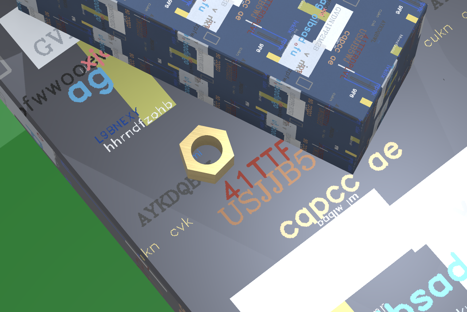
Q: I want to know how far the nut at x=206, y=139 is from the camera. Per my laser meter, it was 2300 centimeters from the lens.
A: That 2300 centimeters doesn't fit this picture. I'd estimate 94.2 centimeters.
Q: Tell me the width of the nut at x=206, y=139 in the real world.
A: 2.7 centimeters
